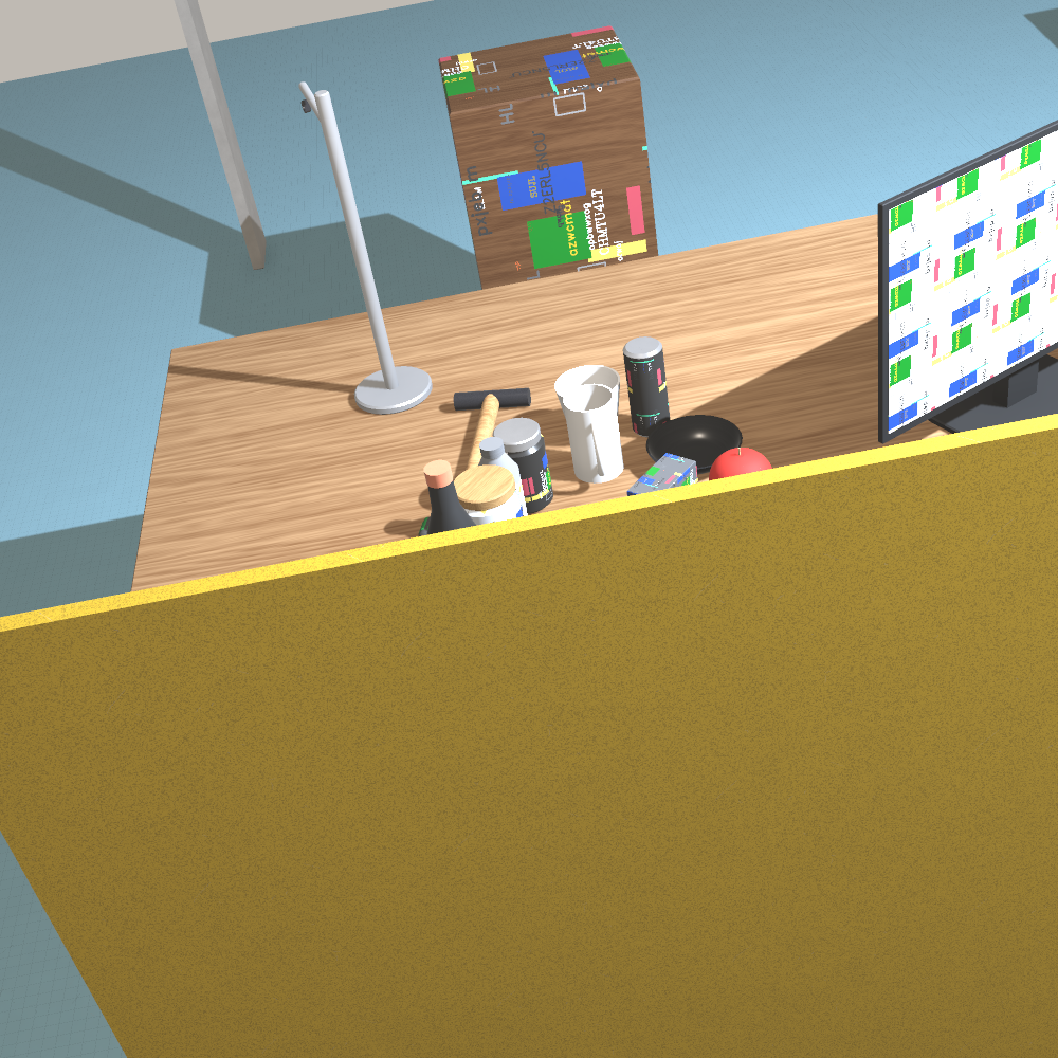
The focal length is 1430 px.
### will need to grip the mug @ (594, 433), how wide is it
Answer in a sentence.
The physical width of the mug @ (594, 433) comes out to 0.06 meters.

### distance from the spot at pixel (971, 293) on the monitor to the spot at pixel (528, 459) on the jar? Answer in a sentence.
A straight line from the spot at pixel (971, 293) on the monitor to the spot at pixel (528, 459) on the jar would be 0.58 meters long.

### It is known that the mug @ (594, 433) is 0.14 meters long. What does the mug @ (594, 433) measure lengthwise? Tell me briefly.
The longest visible dimension of the mug @ (594, 433) is 0.14 meters.

